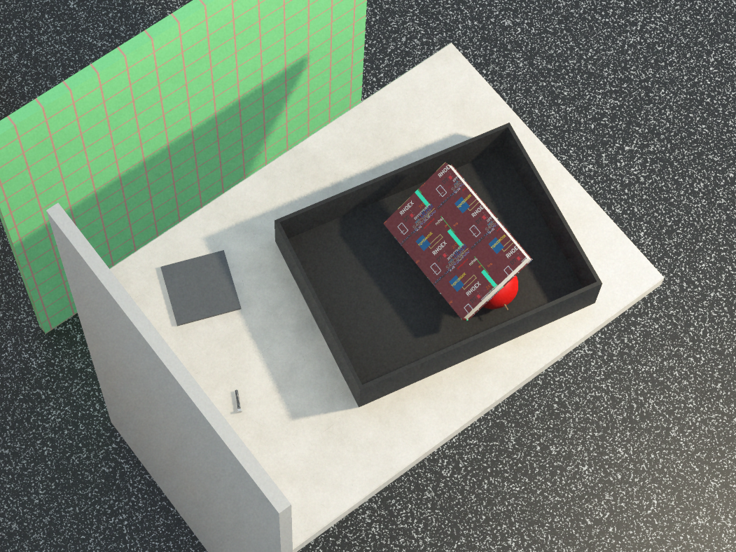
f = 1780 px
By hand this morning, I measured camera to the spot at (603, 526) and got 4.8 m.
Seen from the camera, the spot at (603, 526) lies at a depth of 4.8 m.
